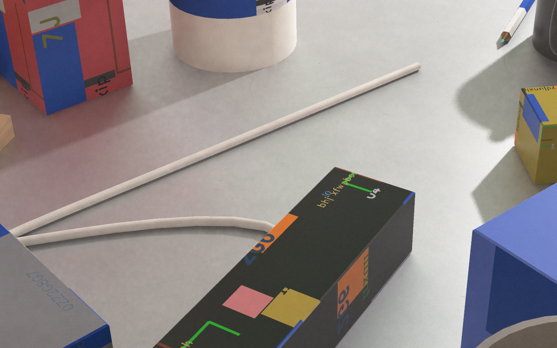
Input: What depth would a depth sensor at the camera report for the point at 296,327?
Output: 428 mm.
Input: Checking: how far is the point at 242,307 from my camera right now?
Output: It's 438 mm away.
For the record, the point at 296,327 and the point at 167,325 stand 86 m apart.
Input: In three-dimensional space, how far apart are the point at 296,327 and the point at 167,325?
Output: About 86 mm, going by the photo. Is 86 m a typo?
